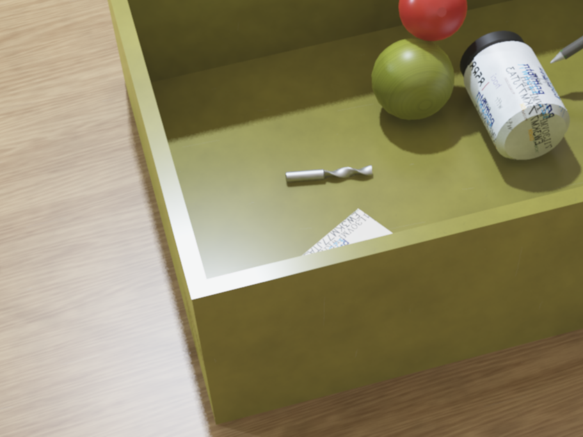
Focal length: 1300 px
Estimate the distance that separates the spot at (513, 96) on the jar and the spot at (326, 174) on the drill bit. 18 centimeters
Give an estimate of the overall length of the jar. 12 centimeters
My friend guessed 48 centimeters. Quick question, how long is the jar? 12 centimeters
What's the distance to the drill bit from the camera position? 117 centimeters
